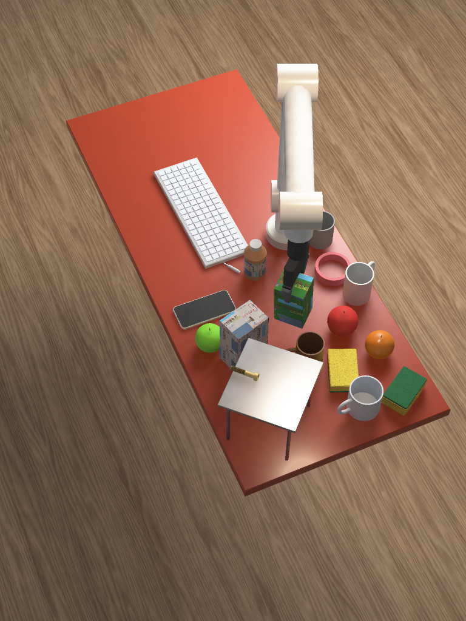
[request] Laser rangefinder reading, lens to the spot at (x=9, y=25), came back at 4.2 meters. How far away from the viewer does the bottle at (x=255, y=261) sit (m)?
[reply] The depth is 2.54 meters.
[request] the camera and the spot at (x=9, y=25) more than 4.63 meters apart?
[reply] Nope.
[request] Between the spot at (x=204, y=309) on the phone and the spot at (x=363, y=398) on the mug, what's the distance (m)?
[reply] It comes to 0.43 meters.
